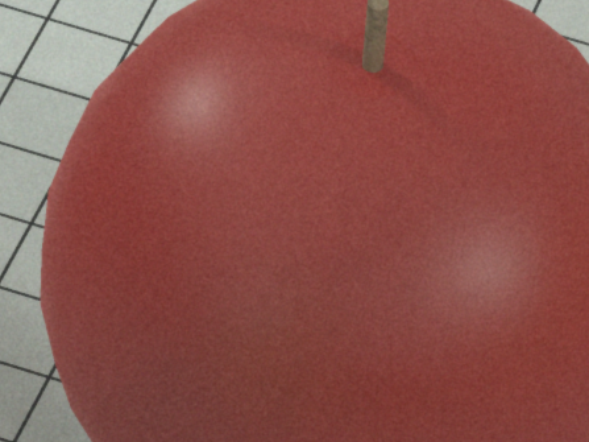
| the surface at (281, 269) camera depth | 0.67 meters. |
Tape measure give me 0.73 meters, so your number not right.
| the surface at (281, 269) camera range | 0.73 meters. |
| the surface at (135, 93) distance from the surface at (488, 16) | 0.05 meters. |
